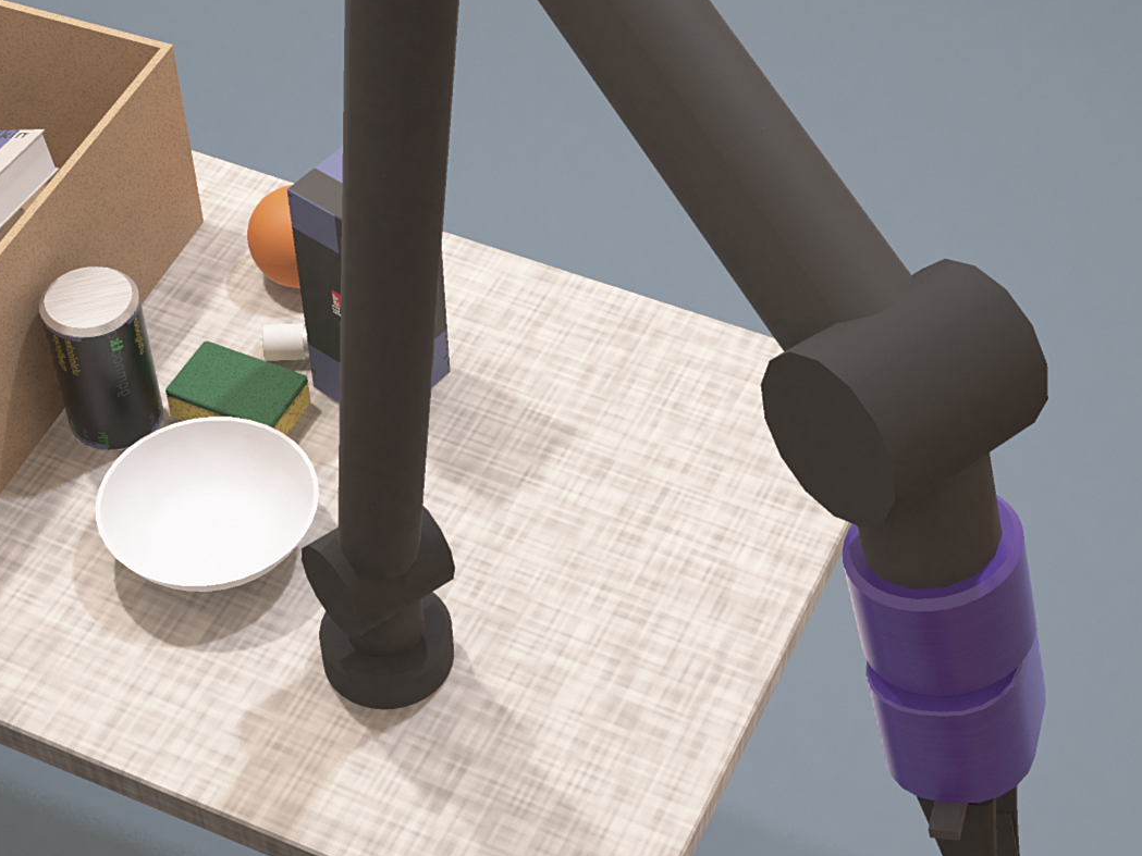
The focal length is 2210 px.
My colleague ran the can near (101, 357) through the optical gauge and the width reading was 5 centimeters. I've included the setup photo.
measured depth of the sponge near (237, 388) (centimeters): 119
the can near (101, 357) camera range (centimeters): 113
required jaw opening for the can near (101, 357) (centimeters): 5
